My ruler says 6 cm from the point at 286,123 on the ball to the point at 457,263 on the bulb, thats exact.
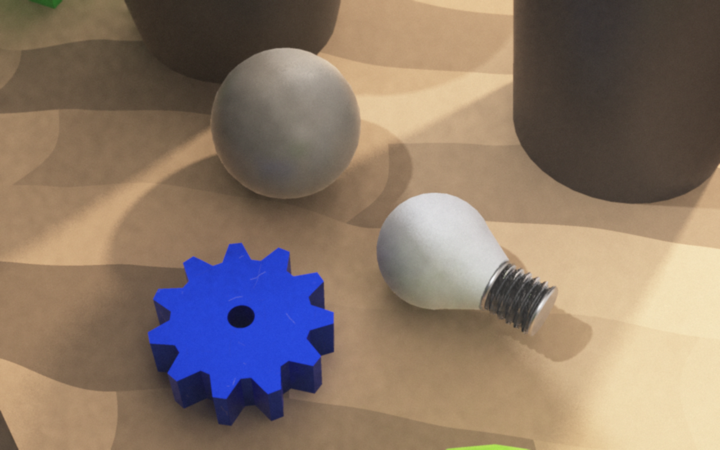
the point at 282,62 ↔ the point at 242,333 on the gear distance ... 8 cm
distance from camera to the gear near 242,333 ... 27 cm
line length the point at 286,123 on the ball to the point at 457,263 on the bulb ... 6 cm
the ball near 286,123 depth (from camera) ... 28 cm
